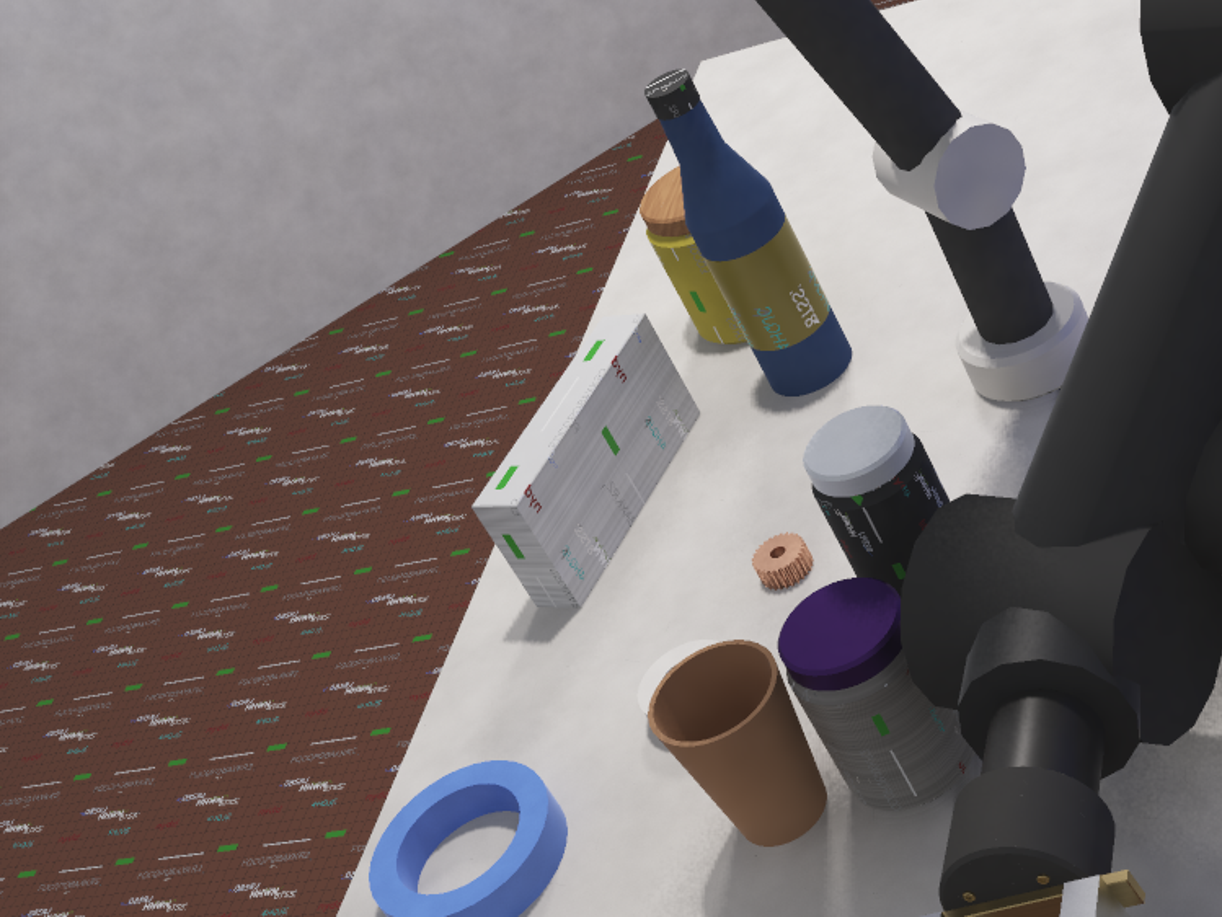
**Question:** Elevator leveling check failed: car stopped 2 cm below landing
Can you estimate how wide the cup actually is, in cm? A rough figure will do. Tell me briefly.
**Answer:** I'd say 6 cm.

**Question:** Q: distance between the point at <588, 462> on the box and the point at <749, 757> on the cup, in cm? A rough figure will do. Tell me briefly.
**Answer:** About 33 cm, straight-line.

